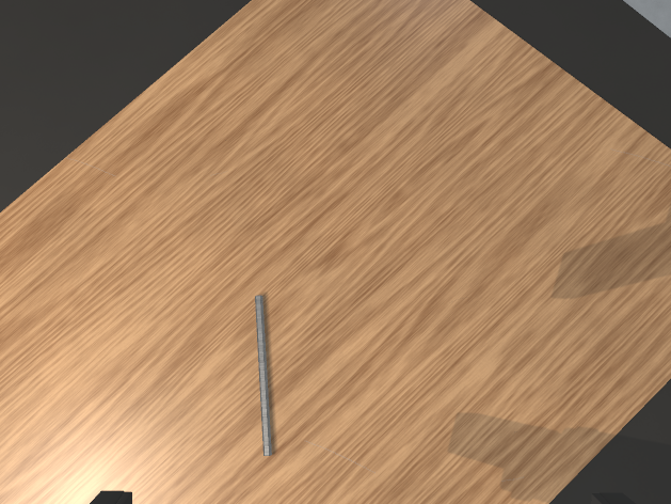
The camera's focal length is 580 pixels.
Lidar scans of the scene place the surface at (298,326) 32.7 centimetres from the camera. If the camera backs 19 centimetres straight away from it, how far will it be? 51.7 centimetres
